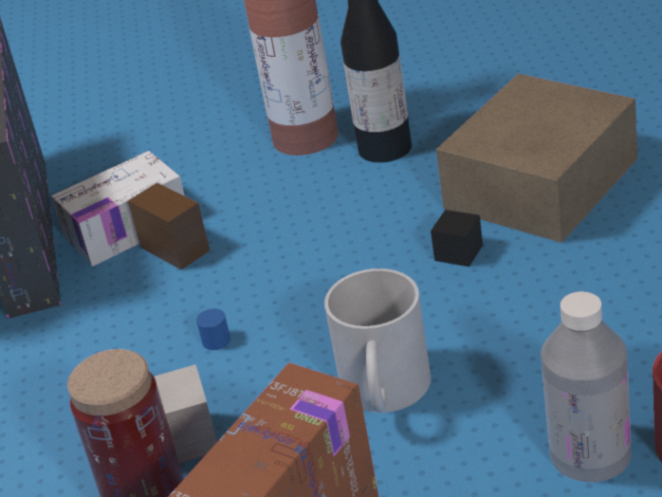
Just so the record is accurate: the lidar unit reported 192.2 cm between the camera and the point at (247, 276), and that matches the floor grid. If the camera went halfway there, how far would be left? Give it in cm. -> 96.1cm.
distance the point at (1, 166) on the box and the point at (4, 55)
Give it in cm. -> Roughly 27.7cm.
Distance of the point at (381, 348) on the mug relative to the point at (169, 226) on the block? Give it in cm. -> Roughly 43.1cm.
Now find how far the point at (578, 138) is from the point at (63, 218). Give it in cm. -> Roughly 72.8cm.
